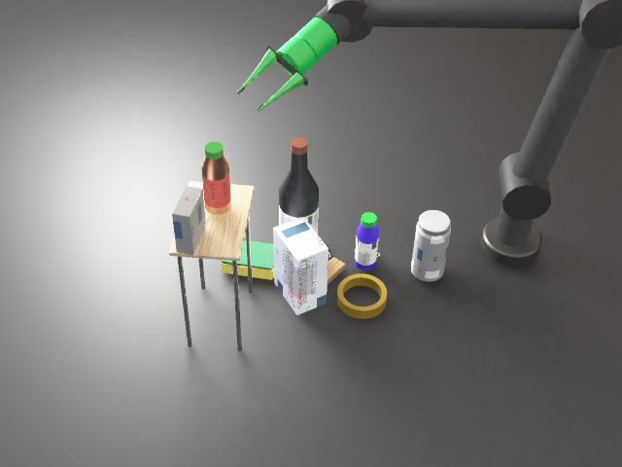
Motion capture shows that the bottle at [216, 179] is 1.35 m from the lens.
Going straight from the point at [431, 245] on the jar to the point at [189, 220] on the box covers 0.46 m.
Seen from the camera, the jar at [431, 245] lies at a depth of 1.56 m.
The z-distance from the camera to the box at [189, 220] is 1.29 m.
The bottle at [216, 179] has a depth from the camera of 1.35 m.
